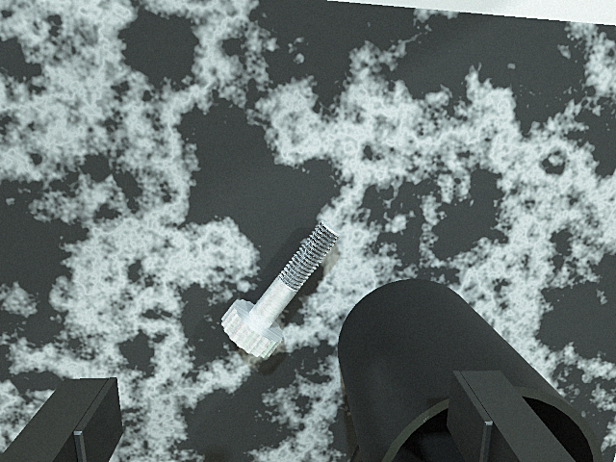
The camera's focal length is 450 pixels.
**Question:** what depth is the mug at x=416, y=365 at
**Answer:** 0.156 metres

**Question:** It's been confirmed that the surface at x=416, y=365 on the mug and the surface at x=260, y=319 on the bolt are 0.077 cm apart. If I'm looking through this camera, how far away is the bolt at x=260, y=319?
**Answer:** 0.205 metres

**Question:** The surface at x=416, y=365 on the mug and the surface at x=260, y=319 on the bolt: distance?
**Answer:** Roughly 0.077 metres. The 0.077 cm figure must have the wrong number or unit.

